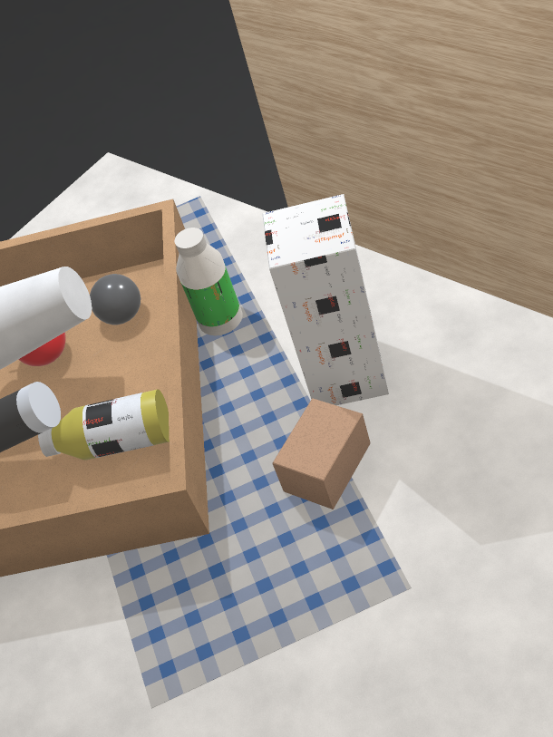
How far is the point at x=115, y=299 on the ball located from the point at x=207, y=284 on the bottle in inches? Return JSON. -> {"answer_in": 4.7}
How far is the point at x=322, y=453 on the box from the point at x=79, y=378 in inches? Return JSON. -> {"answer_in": 12.8}
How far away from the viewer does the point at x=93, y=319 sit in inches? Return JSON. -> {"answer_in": 45.2}
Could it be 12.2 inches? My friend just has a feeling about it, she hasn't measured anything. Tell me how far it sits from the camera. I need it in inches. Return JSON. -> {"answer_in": 45.2}
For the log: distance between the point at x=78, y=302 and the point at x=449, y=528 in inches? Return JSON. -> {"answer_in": 16.7}
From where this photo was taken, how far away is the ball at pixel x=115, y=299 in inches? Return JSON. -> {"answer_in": 43}
